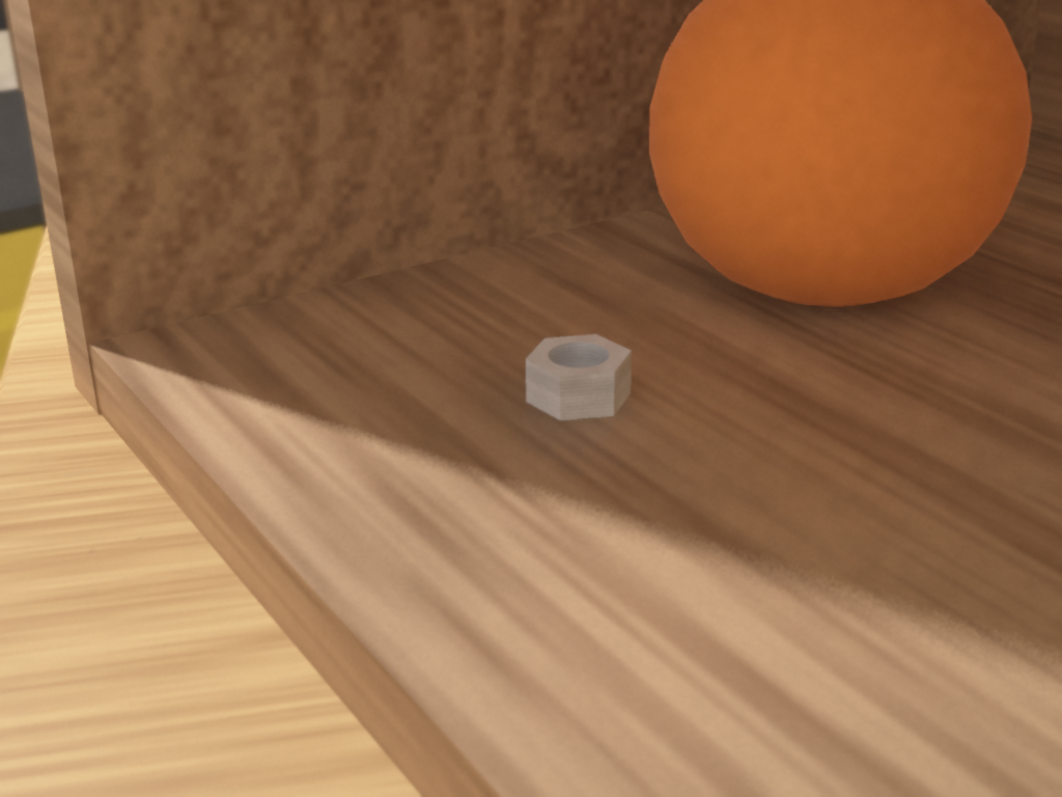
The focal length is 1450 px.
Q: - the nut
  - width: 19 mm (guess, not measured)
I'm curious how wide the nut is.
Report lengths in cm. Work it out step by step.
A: Distance from the camera ≈ 24.9 cm
Edges: (526, 377), (630, 377)
Apparent size = 630 - 526 = 104 px
Physical size = distance from the camera · apparent size / focal length = 24.9 · 104 / 1450 = 1.8 cm
